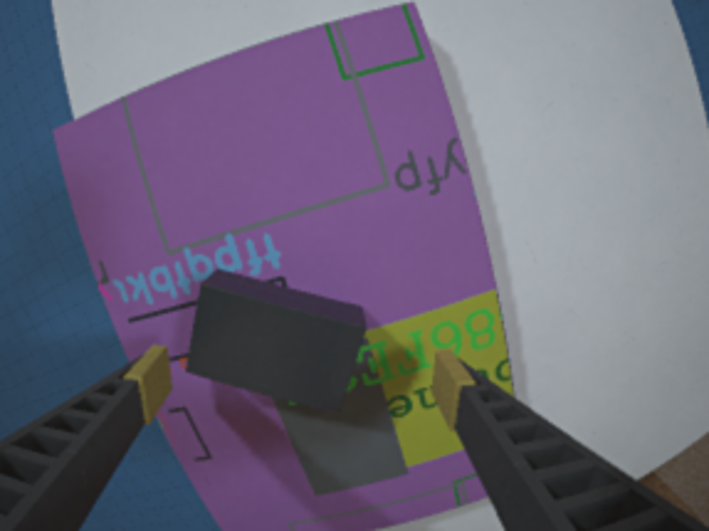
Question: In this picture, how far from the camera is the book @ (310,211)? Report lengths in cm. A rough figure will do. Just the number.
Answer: 14

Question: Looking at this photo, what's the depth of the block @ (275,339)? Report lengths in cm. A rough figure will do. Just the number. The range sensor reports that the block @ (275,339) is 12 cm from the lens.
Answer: 12

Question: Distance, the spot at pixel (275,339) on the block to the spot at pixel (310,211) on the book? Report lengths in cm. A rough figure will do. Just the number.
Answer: 4

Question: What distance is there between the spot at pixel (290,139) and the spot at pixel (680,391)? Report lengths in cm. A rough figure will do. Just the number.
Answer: 24

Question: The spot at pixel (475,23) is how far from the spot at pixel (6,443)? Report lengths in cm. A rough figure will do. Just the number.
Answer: 19

